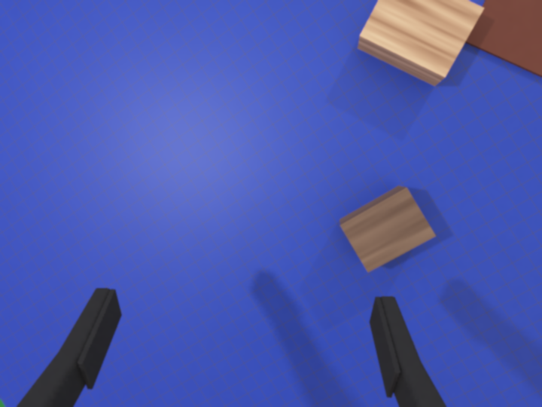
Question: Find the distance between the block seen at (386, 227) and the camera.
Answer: 19.9 centimeters

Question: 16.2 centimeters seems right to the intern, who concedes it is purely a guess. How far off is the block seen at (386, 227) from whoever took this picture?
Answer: 19.9 centimeters

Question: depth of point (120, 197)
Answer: 24.8 centimeters

